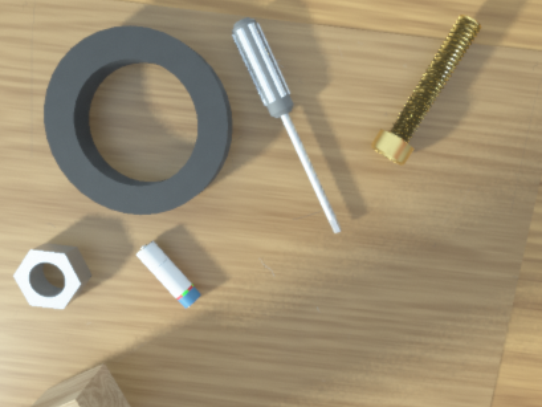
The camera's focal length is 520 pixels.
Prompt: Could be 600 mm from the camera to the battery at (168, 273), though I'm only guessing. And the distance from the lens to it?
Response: 352 mm

